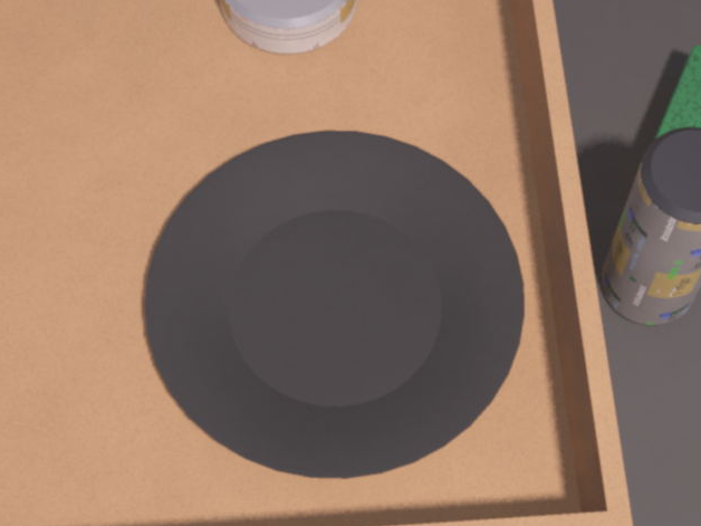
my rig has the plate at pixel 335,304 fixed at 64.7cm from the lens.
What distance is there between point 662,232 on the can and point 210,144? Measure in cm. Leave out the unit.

22.8

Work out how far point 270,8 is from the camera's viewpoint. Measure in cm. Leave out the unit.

68.4

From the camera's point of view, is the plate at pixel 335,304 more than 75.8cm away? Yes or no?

no

